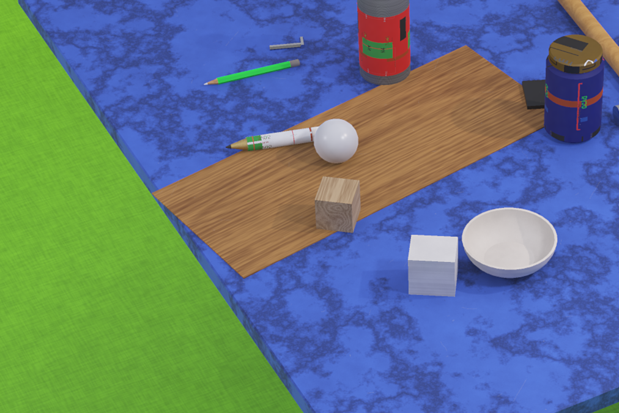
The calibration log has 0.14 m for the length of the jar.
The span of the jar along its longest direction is 0.14 m.
